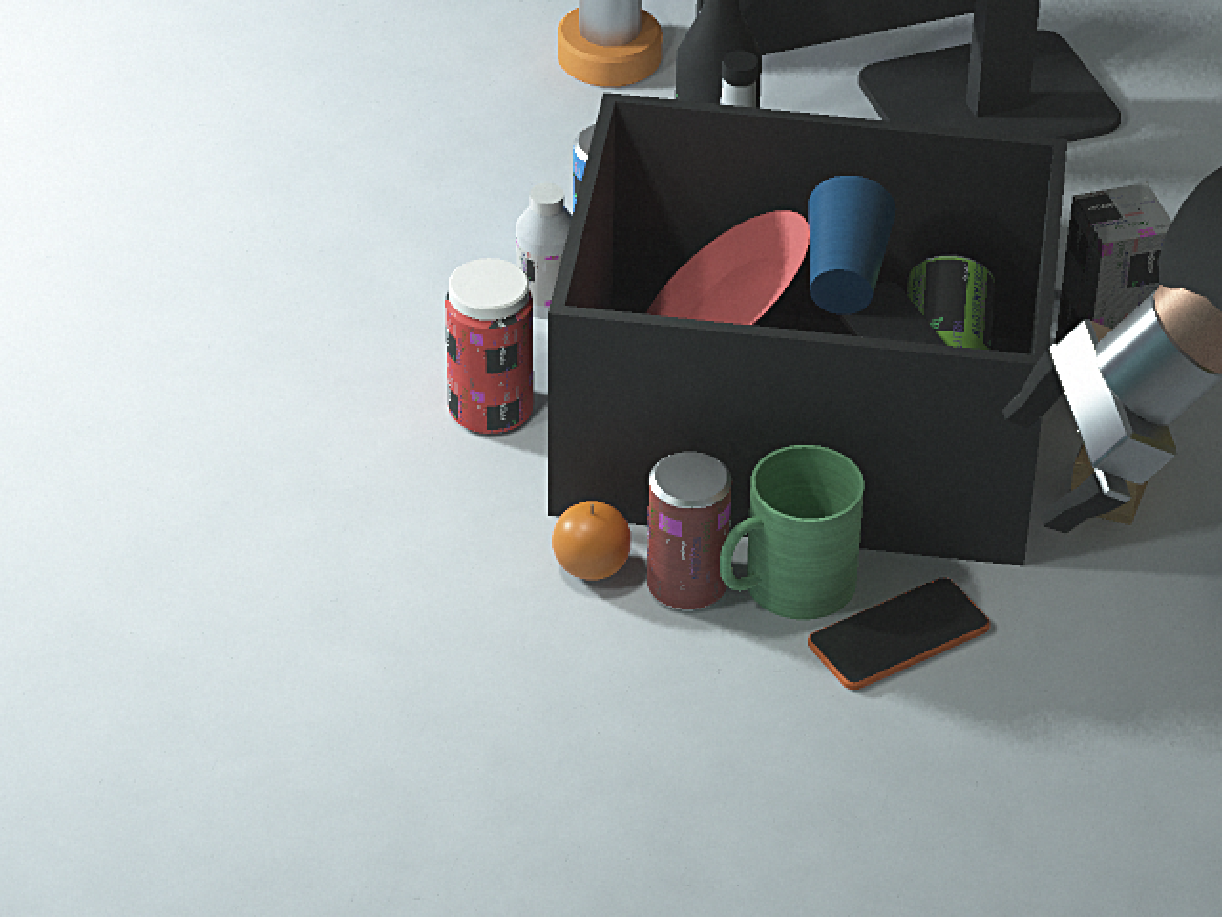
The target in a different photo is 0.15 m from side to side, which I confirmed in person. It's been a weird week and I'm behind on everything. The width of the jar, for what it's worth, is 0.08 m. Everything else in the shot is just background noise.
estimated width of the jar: 0.08 m
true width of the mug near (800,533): 0.12 m
